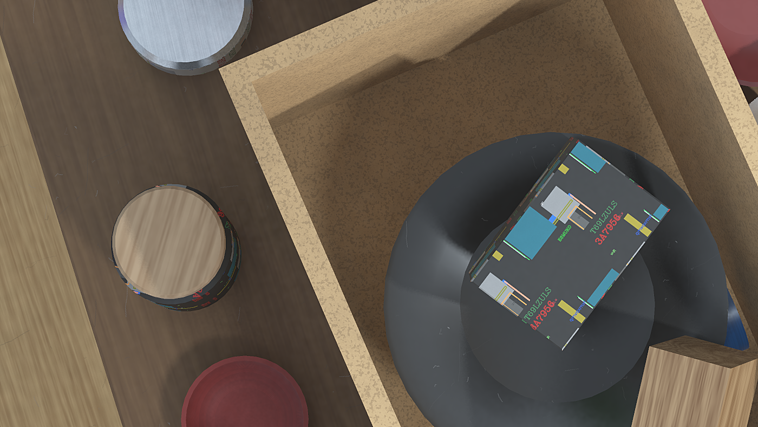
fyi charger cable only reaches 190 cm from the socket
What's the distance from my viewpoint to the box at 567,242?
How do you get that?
True size ≈ 9.9 cm
Opposite edges: (513, 314), (621, 172)
Size in the image = √((621 - 513)² + (314 - 172)²) = 178 px
Focal length ≈ 2240 px
Depth = focal length · true size / size in the image = 2240 · 9.9 / 178 = 124.6 cm
